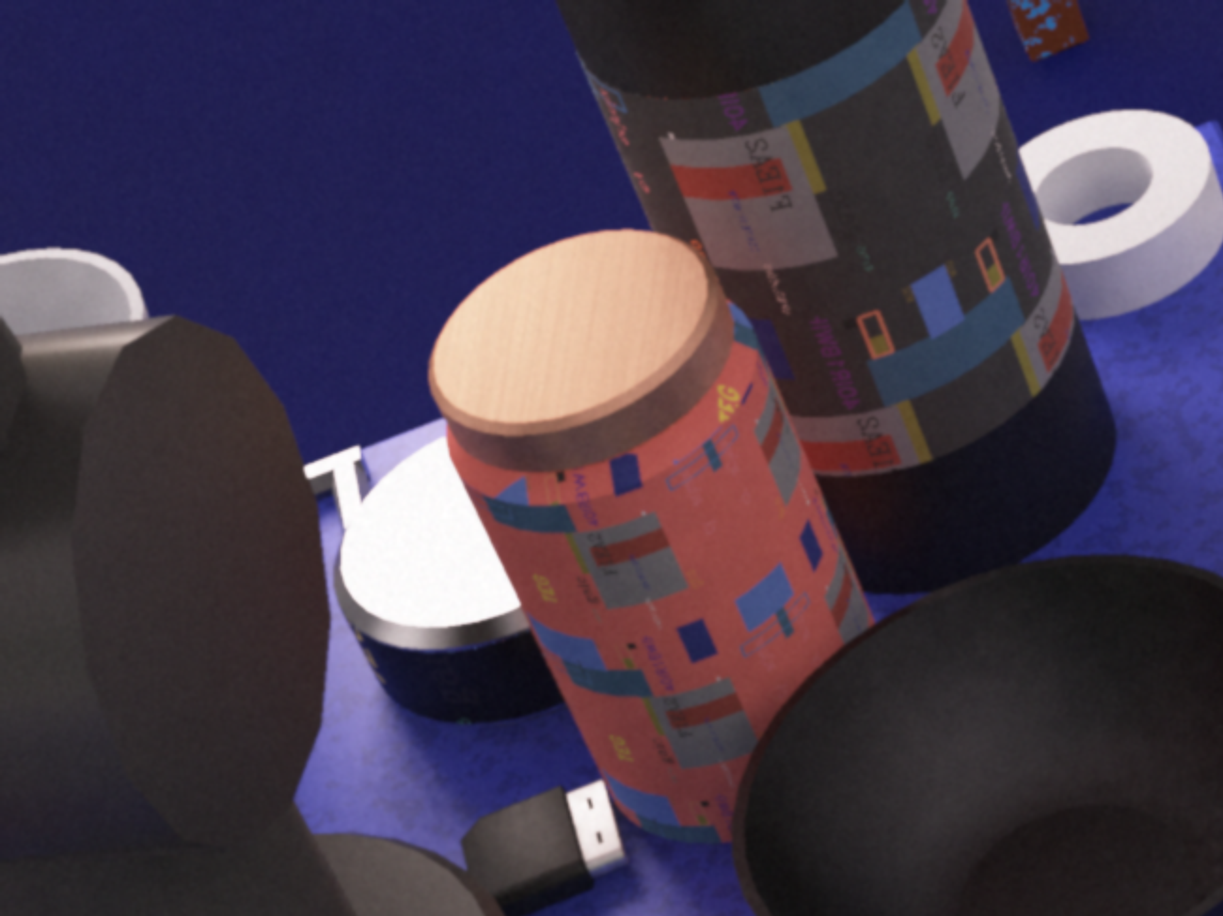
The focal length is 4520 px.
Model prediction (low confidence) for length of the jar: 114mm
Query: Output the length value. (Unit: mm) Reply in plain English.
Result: The span of the jar along its longest direction is 120mm.
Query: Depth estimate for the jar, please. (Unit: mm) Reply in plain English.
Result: The camera sees the jar at a depth of 986mm.
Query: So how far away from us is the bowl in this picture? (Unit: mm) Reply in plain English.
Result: The bowl sits 1033mm from the camera.
